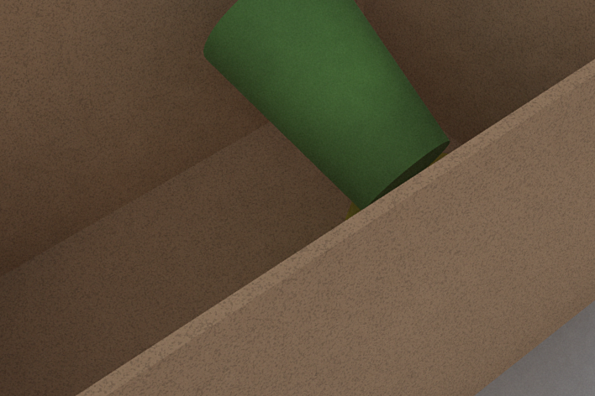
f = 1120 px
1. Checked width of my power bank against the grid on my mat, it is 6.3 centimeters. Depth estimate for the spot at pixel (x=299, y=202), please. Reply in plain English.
The distance from the camera to the spot at pixel (x=299, y=202) is 57.6 centimeters.
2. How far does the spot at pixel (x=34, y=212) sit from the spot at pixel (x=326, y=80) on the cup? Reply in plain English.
A string stretched from the spot at pixel (x=326, y=80) on the cup to the spot at pixel (x=34, y=212) would measure 16.6 centimeters.
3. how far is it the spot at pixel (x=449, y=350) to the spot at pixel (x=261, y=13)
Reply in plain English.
The distance from the spot at pixel (x=449, y=350) to the spot at pixel (x=261, y=13) is 15.8 centimeters.
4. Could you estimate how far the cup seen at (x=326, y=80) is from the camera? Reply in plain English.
Measured from the camera, the cup seen at (x=326, y=80) is 46.2 centimeters away.
